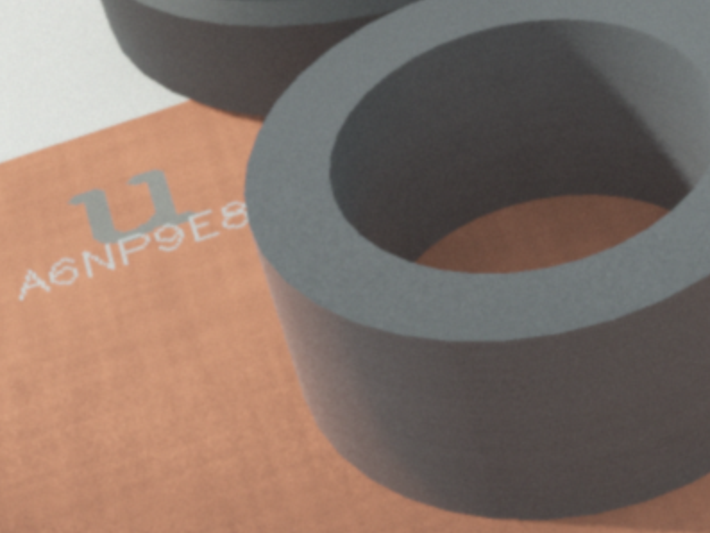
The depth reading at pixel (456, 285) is 384 mm.
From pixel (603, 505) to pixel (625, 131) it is 90 mm.
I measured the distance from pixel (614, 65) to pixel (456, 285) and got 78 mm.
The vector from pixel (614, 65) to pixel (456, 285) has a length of 78 mm.
